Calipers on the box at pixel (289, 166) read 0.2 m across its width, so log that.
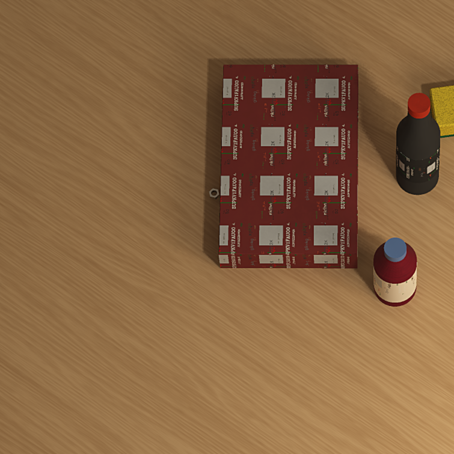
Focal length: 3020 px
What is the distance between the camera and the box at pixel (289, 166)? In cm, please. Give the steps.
True size ≈ 20.0 cm, as given
Endpoints: (220, 166), (357, 166)
Size in the image = 357 − 220 = 137 px
Distance = focal length × true size ÷ size in the image = 3020 × 20.0 ÷ 137 = 440.9 cm
